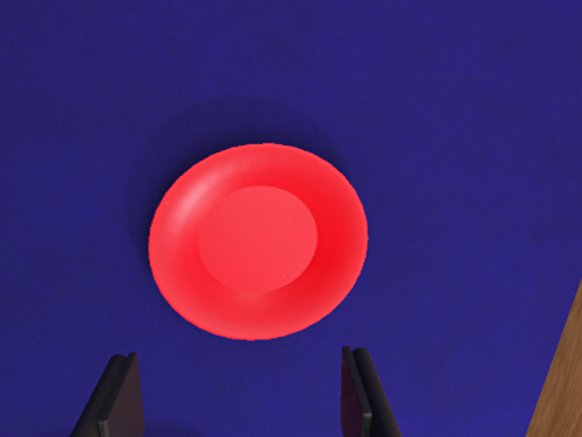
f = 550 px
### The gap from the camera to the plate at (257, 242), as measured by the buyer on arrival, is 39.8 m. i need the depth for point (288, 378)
approx. 46 centimeters

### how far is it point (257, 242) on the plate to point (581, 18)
approx. 26 centimeters

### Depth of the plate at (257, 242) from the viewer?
It looks closer to 39.8 centimeters, so I'd double-check that 39.8 m.

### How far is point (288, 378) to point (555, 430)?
approx. 52.8 centimeters

